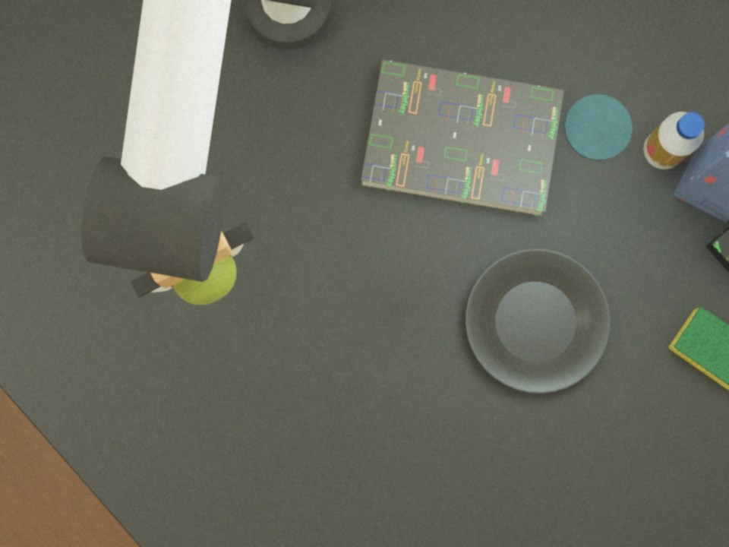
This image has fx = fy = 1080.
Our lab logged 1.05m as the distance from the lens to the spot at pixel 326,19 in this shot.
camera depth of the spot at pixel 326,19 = 1.05m
